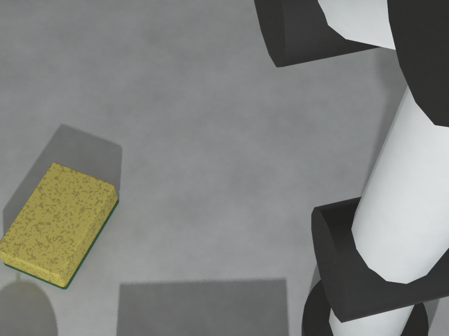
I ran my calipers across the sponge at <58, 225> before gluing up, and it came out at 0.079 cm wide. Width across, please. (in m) Roughly 0.079 m. The 0.079 cm figure must have the wrong number or unit.
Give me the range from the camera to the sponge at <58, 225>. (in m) 0.777 m
